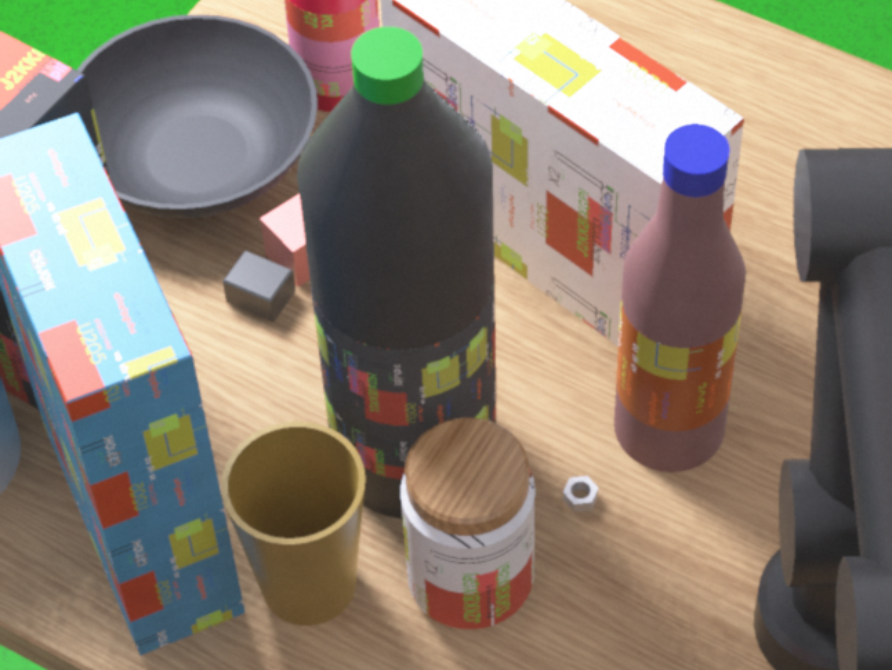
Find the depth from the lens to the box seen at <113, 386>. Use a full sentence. Along the camera's viewing axis, the box seen at <113, 386> is 951 mm out.
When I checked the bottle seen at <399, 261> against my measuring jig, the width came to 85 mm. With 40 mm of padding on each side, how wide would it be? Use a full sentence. Going by the figure you gave, it's 165 mm.
